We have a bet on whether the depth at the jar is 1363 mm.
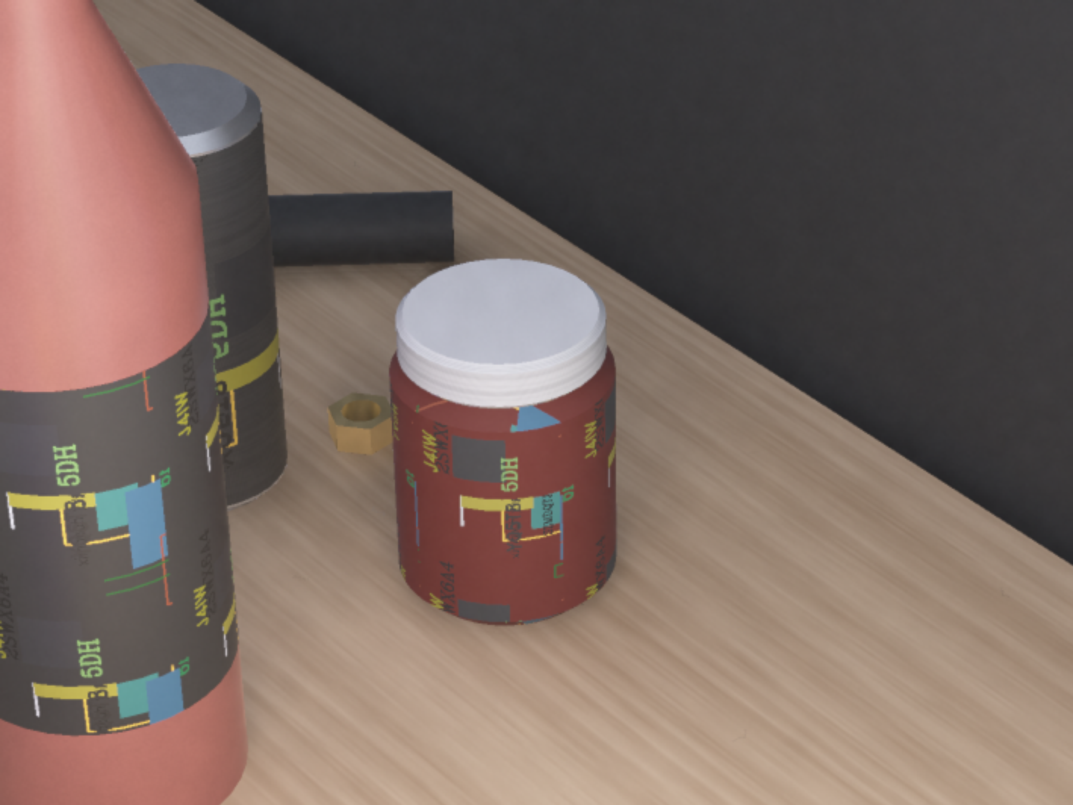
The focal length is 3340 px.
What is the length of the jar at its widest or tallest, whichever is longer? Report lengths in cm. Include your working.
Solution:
Distance ≈ 98.2 cm
Edge pixels: (502, 259), (502, 625)
Size in pixels = 625 − 259 = 366 px
Physical size = distance × size in pixels / focal length = 98.2 × 366 / 3340 = 10.8 cm
